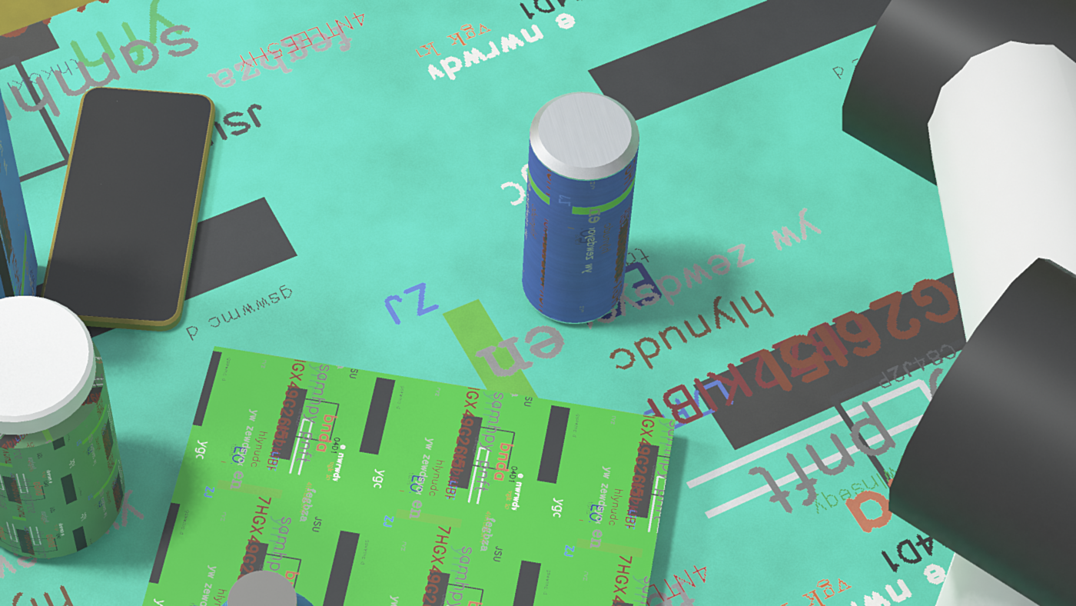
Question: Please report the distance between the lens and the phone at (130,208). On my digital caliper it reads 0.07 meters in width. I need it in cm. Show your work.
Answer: Real size = 7.0 cm, as given
Endpoints: (60, 195), (197, 219)
Apparent size = sqrt((197 - 60)^2 + (219 - 195)^2) = 139 px
Focal length: about 2710 px
Depth = focal length * real size / apparent size = 2710 * 7.0 / 139 = 136.5 cm
